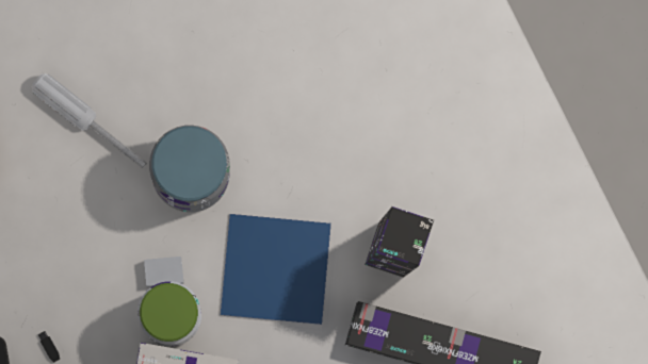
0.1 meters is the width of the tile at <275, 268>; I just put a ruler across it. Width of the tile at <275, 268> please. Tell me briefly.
From what you told me, 0.1 meters.
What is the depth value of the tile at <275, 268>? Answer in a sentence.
That's 2.36 meters.
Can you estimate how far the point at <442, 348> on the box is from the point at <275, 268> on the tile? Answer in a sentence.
I get 0.18 meters.
